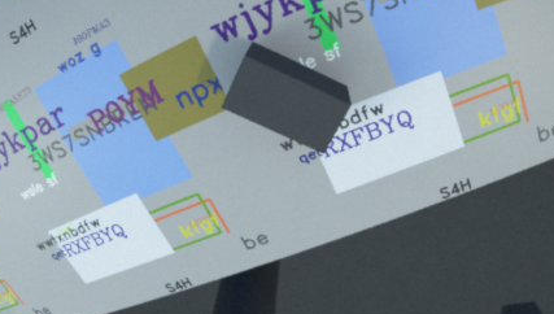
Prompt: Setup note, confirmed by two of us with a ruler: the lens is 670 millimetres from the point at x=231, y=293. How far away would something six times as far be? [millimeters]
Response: 4020 millimetres

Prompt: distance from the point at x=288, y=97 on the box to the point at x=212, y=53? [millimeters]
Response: Approximately 85 millimetres

